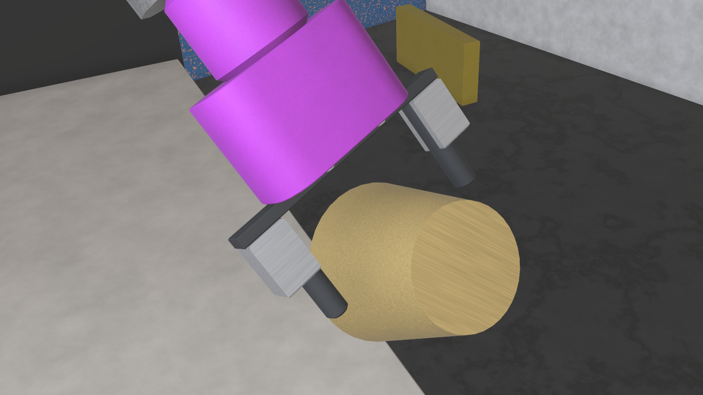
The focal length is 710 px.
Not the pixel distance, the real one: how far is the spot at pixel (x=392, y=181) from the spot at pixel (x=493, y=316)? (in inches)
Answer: Around 85.8 inches, point to point.
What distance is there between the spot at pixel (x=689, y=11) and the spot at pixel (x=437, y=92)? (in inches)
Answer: Close to 110.8 inches.
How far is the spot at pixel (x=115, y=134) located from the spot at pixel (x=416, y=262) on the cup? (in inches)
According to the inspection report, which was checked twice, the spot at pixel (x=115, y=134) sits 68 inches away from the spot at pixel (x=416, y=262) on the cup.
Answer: 68 inches
